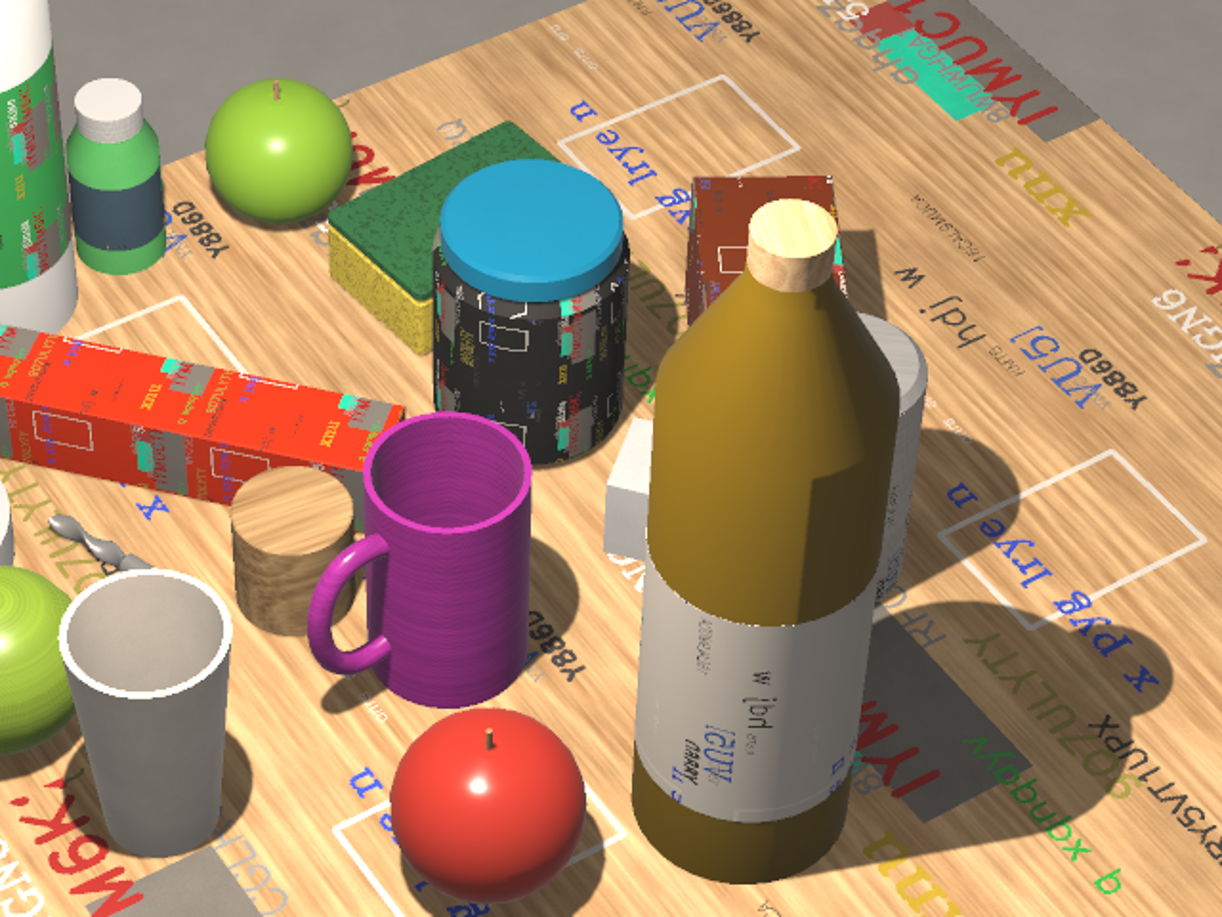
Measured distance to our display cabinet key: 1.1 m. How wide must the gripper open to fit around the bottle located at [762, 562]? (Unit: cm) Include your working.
Depth ≈ 128.4 cm
Edges: (648, 534), (880, 548)
Span in the image = √((880 − 648)² + (548 − 534)²) = 232 px
Focal length ≈ 3500 px
Actual span = depth × span in the image / focal length = 128.4 × 232 / 3500 = 8.5 cm
